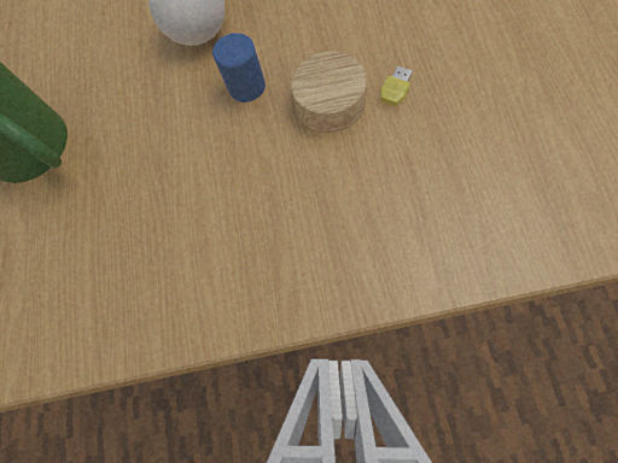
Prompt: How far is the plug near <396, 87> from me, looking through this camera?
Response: It's 323 millimeters away.

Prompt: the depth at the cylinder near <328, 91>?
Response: About 308 millimeters from the camera.

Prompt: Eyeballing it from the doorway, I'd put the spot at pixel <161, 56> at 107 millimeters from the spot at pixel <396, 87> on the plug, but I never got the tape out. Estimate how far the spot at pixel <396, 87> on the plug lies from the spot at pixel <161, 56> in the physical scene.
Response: Looks like 201 millimeters.

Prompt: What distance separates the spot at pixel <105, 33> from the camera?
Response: Its depth is about 386 millimeters.

